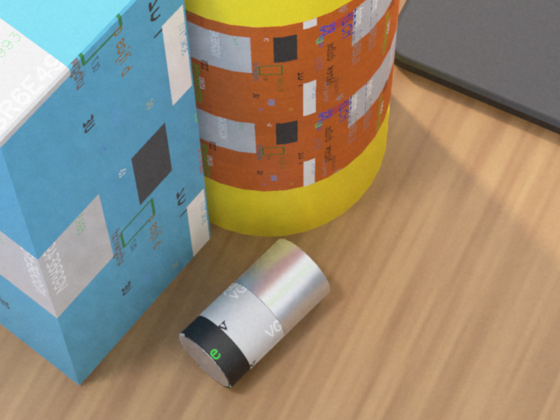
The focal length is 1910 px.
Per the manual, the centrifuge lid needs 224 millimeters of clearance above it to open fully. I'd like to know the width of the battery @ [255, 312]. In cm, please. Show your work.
Distance from the camera: about 66.1 cm
Edges: (230, 286), (280, 338)
Apparent size = sqrt((280 - 230)^2 + (338 - 286)^2) = 72 px
Physical size = distance from the camera * apparent size / focal length = 66.1 * 72 / 1910 = 2.5 cm
